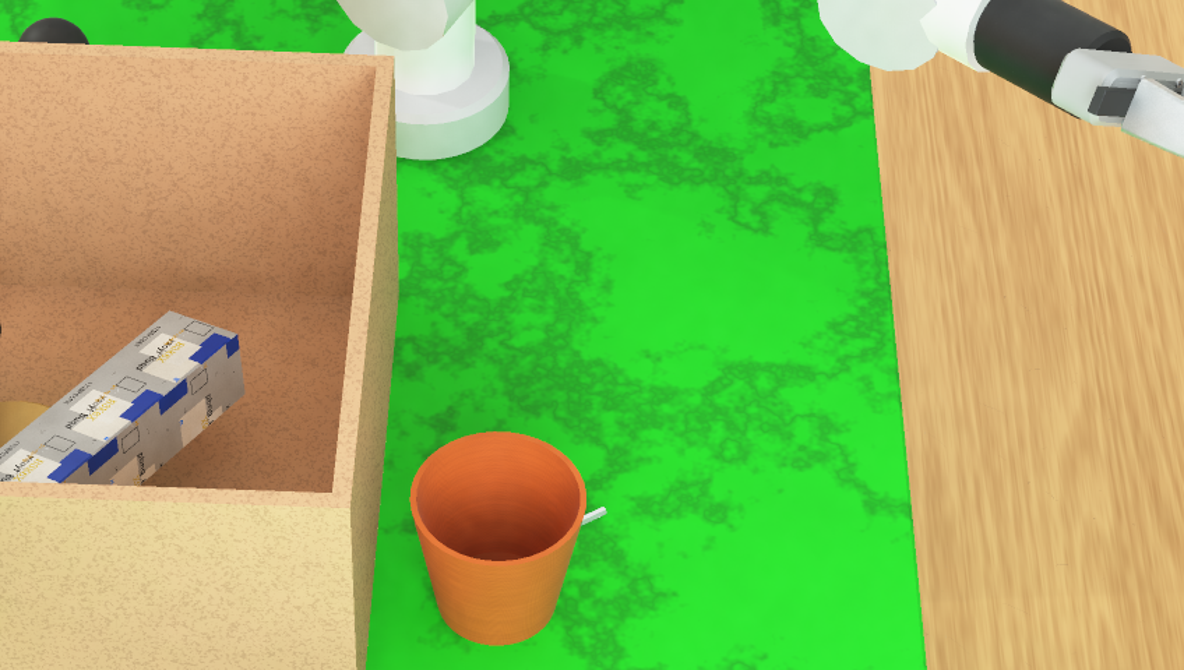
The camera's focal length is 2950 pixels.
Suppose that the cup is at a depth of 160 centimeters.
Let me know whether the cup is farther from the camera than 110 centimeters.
Yes.
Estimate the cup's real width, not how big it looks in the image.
9 centimeters.
